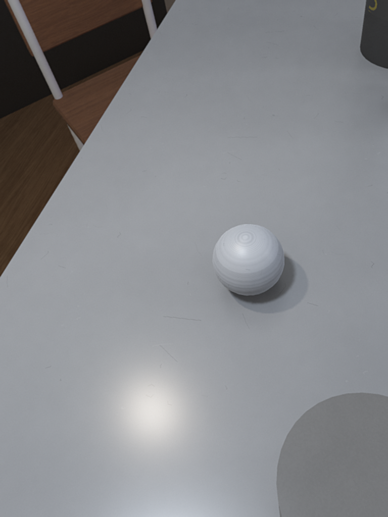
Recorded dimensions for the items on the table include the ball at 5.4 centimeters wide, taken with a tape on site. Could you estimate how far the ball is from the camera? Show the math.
Actual size = 5.4 cm (from the question)
Opposite edges: (212, 259), (284, 259)
Size in the image = 284 − 212 = 72 px
Focal length ≈ 430 px
Distance from the camera = focal length × actual size ÷ size in the image = 430 × 5.4 ÷ 72 = 32.2 cm
